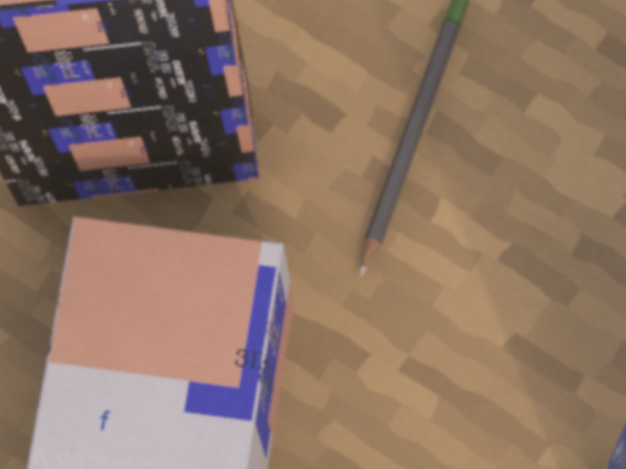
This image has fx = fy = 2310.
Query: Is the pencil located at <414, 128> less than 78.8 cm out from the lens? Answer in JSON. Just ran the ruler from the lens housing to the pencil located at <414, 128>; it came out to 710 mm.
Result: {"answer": true}
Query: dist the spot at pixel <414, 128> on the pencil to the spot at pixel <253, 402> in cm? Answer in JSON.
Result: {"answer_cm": 12.2}
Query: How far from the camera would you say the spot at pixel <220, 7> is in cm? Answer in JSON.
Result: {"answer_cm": 58.2}
